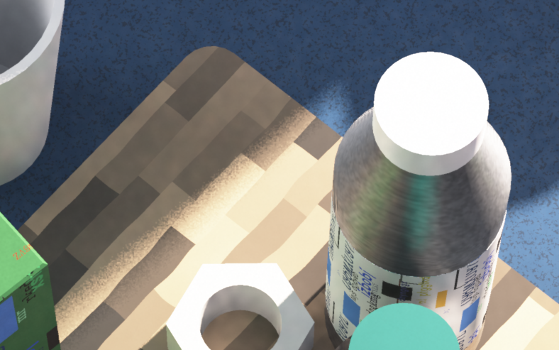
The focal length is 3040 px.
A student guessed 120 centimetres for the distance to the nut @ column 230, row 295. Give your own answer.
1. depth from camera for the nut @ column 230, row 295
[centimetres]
92.1 centimetres, roughly.
